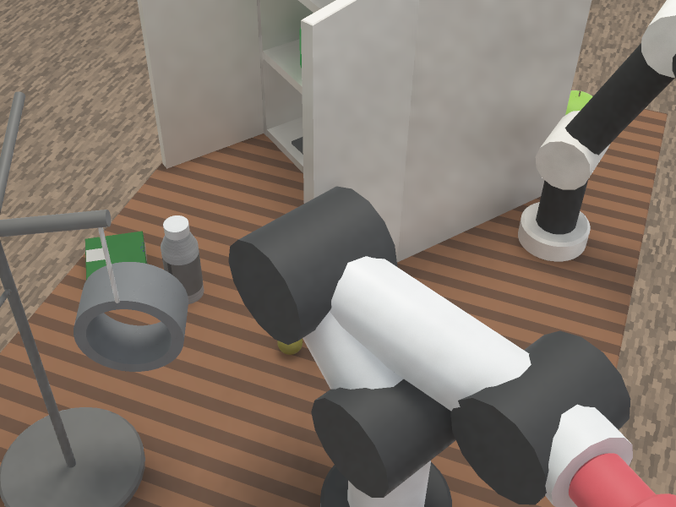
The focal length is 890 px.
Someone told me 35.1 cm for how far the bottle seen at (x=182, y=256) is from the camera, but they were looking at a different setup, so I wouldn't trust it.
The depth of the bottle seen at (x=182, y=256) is 107.2 cm.
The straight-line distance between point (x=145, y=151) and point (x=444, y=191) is 169.5 cm.
